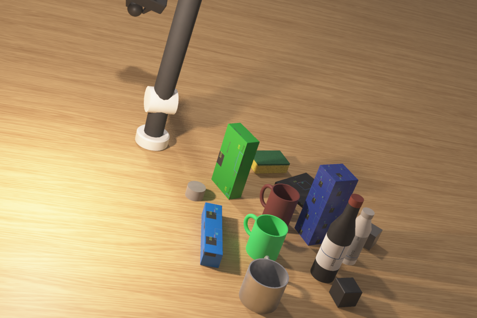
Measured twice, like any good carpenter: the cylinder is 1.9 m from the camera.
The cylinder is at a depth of 1.9 m.
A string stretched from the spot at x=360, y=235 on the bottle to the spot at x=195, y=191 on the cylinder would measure 0.5 m.
